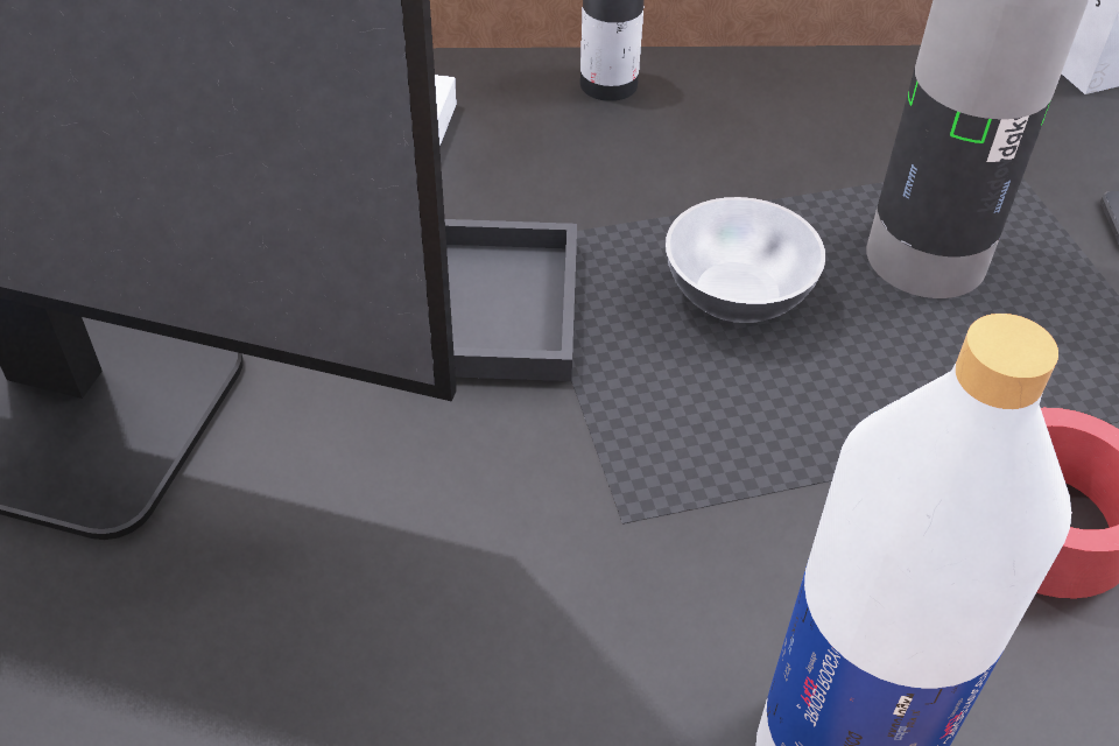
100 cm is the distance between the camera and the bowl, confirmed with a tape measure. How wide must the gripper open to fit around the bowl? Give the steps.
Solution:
Distance from the camera = 100.0 cm, as given
Opposite edges: (668, 259), (824, 259)
Span in pixels = 824 - 668 = 156 px
Focal length ≈ 1220 px
True span = distance from the camera · span in pixels / focal length = 100.0 · 156 / 1220 = 12.8 cm
